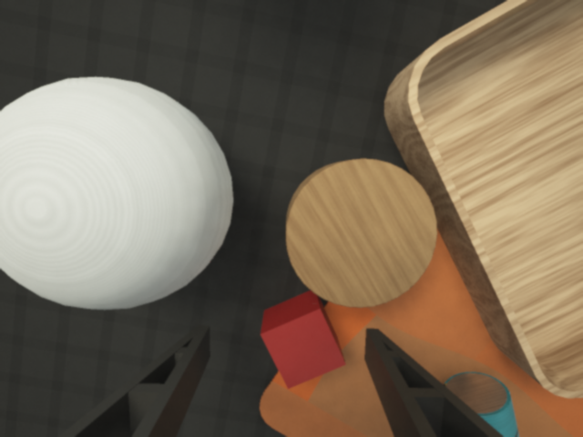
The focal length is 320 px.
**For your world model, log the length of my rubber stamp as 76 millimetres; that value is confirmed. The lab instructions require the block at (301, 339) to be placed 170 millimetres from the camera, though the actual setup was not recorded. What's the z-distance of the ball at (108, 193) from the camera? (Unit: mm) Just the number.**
70

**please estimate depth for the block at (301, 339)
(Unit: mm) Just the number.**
123

